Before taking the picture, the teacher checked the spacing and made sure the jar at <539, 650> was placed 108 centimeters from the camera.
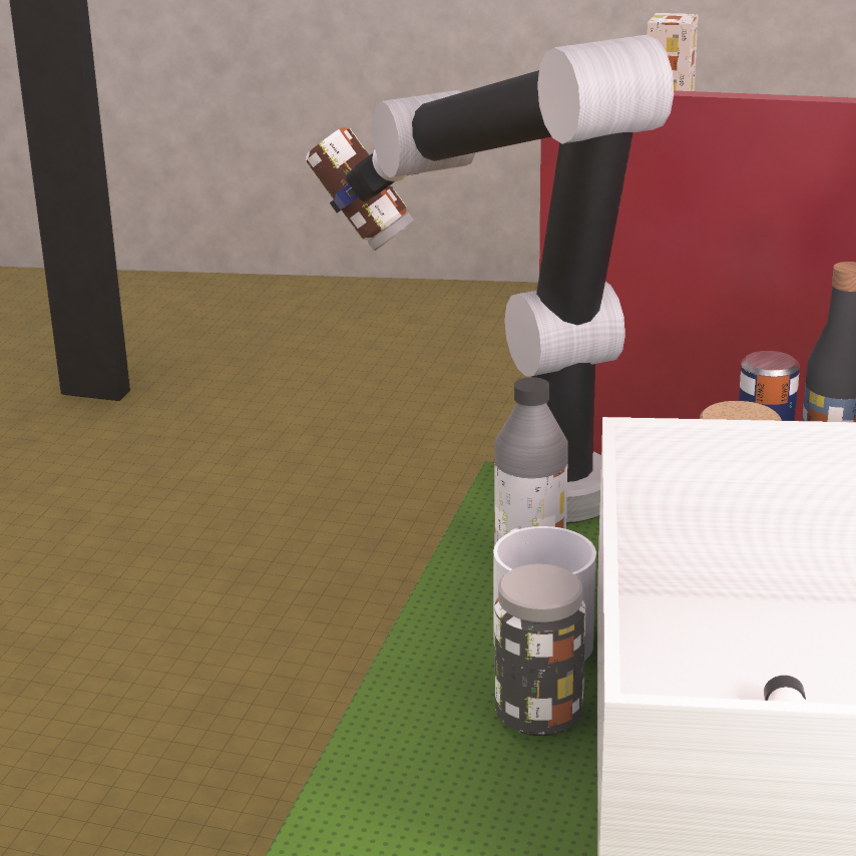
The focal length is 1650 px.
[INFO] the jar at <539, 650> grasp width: 6 centimeters
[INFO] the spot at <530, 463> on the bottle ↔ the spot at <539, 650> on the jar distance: 20 centimeters
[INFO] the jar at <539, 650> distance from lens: 108 centimeters
